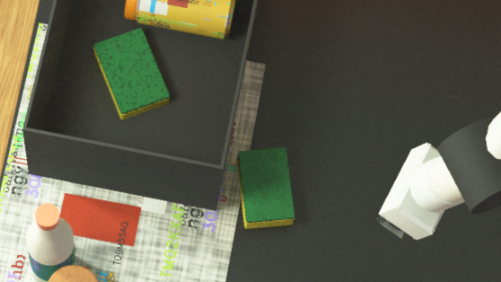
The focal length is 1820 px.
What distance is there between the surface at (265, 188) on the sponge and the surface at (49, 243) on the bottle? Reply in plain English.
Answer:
0.34 m or so.
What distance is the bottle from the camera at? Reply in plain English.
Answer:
It's about 2.26 m away.
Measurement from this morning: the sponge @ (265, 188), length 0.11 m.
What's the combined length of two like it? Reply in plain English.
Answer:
That comes to 0.22 m.
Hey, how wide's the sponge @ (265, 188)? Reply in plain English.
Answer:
0.07 m wide.
